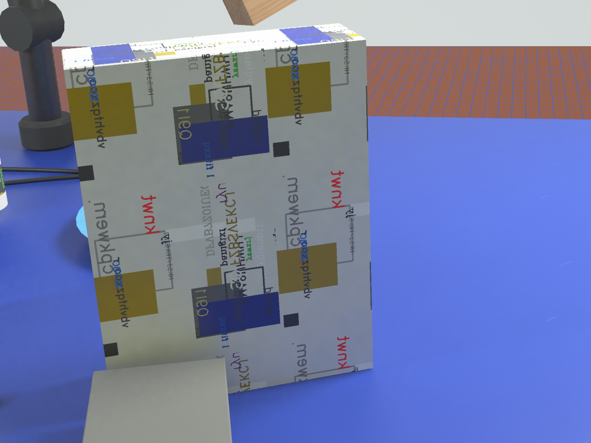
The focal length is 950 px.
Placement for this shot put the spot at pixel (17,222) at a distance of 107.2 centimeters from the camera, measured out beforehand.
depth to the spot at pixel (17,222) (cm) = 107.2
